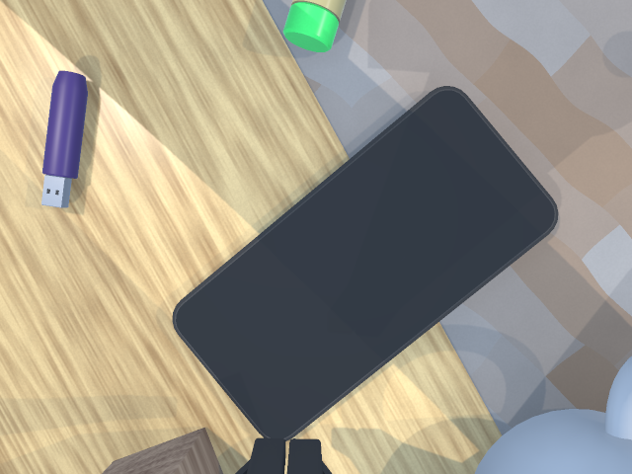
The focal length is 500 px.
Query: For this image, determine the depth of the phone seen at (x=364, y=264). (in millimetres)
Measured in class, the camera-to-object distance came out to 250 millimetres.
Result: 250 millimetres
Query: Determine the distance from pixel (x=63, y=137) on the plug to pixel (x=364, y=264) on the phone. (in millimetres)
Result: 163 millimetres
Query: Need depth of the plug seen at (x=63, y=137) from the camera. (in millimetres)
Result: 252 millimetres
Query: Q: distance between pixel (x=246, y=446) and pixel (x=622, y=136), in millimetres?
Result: 250 millimetres
